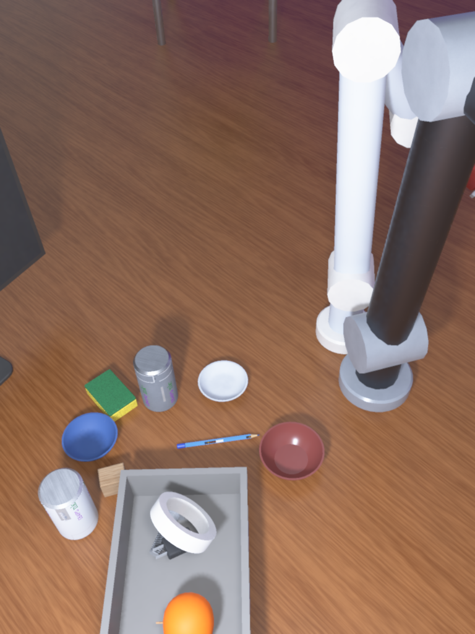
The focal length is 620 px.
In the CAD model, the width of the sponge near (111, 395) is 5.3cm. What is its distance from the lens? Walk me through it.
True size ≈ 5.3 cm (given)
Edges: (98, 406), (123, 384)
Size in pixels = √((123 - 98)² + (406 - 384)²) = 33 px
Distance from the camera = focal length × true size / size in pixels = 620 × 5.3 / 33 = 99.6 cm
